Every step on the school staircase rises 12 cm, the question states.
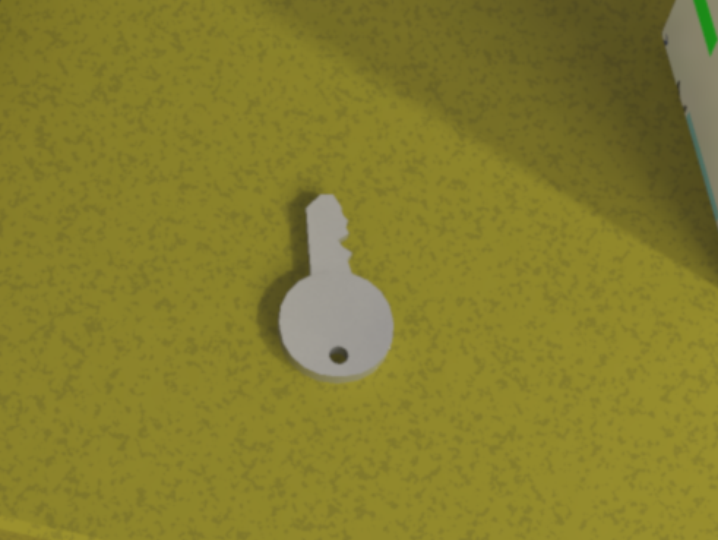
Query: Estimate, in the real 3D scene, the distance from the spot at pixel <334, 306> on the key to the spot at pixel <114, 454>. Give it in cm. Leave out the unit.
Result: 5.5
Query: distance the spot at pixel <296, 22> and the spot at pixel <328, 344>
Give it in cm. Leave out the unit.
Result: 7.8
